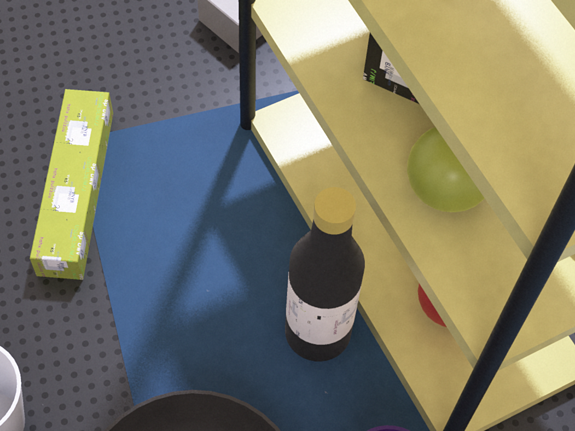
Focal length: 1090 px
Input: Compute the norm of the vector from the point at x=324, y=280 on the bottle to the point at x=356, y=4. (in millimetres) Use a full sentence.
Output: The direct distance between the point at x=324, y=280 on the bottle and the point at x=356, y=4 works out to 228 mm.
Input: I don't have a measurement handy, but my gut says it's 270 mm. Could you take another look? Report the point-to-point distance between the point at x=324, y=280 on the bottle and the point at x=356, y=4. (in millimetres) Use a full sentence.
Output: The Euclidean distance from the point at x=324, y=280 on the bottle to the point at x=356, y=4 measures 228 mm.
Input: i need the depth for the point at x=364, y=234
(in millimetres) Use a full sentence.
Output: Measured from the camera, the point at x=364, y=234 is 1022 mm away.
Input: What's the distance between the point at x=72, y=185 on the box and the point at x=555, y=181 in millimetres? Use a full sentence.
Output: The vector from the point at x=72, y=185 on the box to the point at x=555, y=181 has a length of 514 mm.
